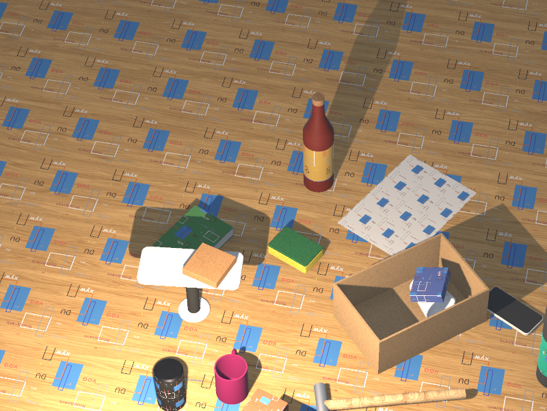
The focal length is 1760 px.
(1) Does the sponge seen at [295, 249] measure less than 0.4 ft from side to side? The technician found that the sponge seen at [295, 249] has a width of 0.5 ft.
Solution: No.
